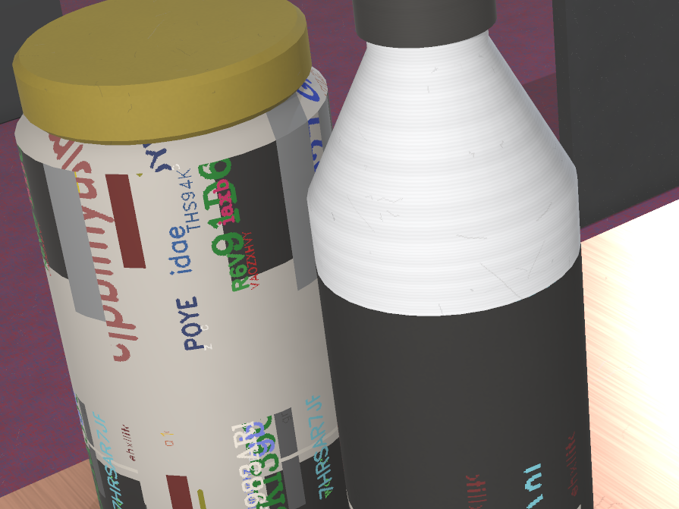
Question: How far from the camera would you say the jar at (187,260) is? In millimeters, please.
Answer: 372 millimeters.

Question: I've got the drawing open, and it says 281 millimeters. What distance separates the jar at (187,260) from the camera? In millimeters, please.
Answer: 281 millimeters.

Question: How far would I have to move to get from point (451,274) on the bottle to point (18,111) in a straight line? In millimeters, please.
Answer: 2332 millimeters.

